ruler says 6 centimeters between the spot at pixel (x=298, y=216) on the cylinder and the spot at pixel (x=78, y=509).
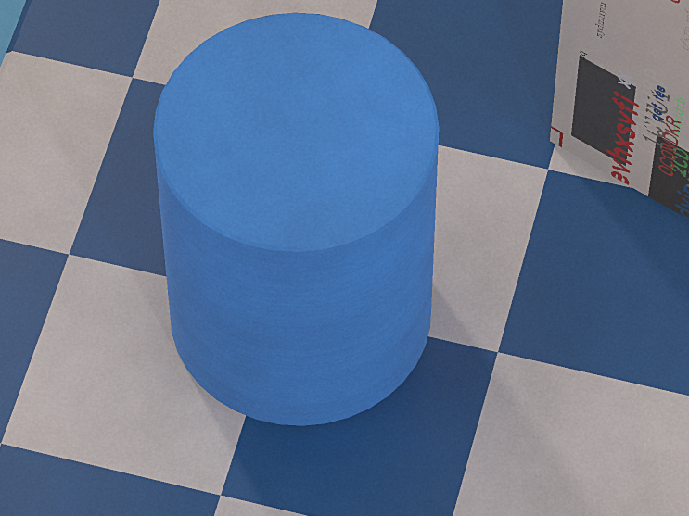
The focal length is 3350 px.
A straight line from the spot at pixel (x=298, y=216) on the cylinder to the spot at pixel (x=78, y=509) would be 6 centimeters long.
